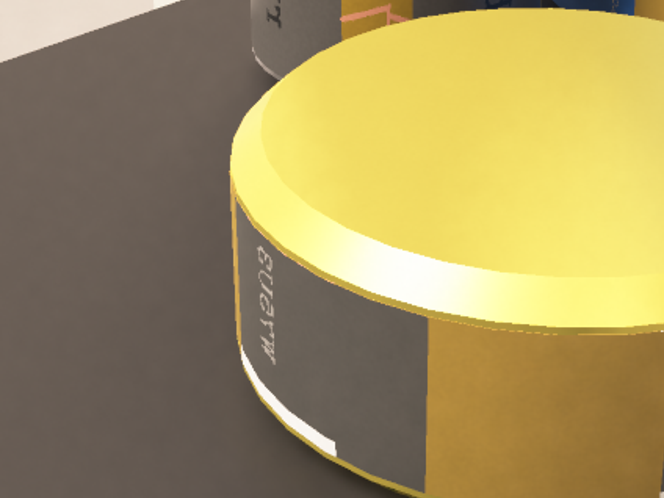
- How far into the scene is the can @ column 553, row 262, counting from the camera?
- 200 millimetres
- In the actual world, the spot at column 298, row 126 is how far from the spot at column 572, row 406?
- 55 millimetres
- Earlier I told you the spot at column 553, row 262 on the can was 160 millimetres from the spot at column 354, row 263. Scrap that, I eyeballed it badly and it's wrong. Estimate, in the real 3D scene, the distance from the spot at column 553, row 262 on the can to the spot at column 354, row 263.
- 23 millimetres
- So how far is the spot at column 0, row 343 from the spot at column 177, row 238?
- 36 millimetres
